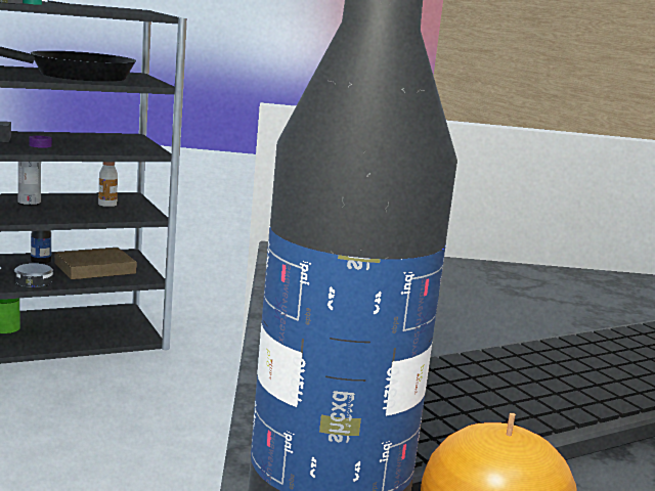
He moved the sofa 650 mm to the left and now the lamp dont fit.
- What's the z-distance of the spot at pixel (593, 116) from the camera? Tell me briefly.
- Around 4306 mm.
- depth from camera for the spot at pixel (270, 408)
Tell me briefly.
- It's 377 mm away.
